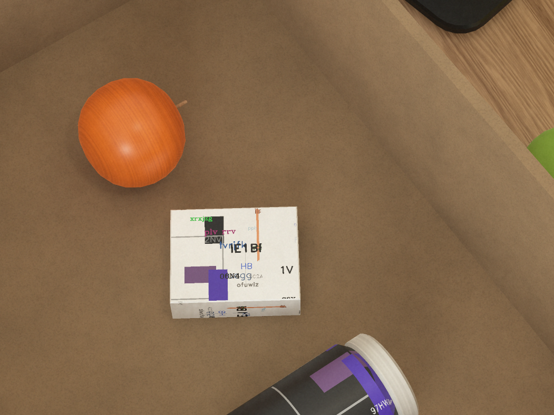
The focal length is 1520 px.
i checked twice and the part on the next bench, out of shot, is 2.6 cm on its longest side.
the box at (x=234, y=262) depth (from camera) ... 103.8 cm.
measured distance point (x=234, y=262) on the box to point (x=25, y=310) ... 15.1 cm.
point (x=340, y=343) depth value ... 104 cm.
